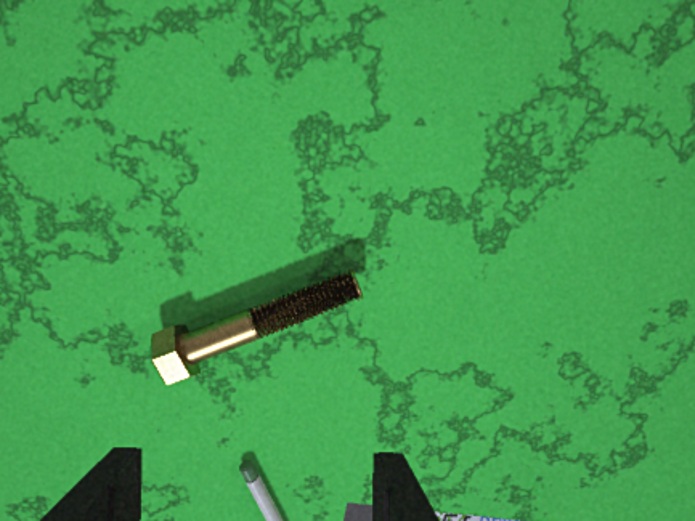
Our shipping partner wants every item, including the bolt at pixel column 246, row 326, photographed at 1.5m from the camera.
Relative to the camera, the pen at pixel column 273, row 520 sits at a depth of 0.307m.
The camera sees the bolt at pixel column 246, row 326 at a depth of 0.248m.
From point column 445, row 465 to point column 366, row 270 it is 0.128m.
